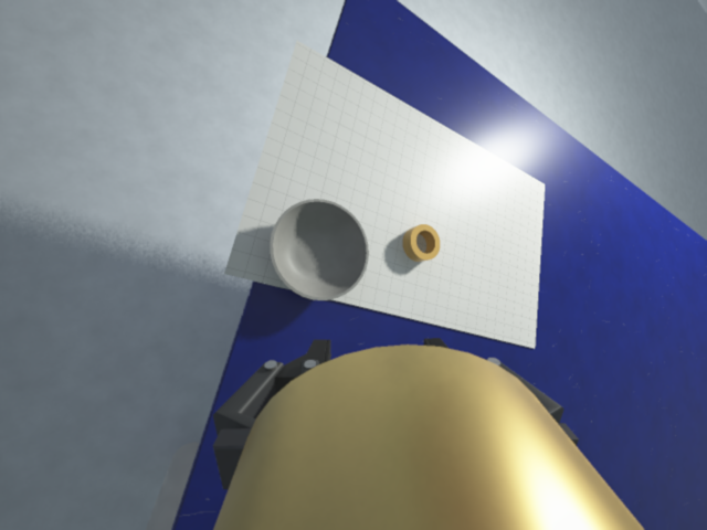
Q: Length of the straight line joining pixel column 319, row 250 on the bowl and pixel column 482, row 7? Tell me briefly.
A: Around 2040 mm.
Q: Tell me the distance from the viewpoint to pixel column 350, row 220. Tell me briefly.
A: 316 mm.
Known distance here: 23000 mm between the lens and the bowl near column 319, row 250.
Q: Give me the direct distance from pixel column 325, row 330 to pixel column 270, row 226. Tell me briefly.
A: Around 134 mm.
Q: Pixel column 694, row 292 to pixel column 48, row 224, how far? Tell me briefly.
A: It comes to 1724 mm.
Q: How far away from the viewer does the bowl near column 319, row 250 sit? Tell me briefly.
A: That 23000 mm doesn't fit this picture. I'd estimate 322 mm.
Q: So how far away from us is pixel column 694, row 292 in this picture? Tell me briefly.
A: Its depth is about 748 mm.
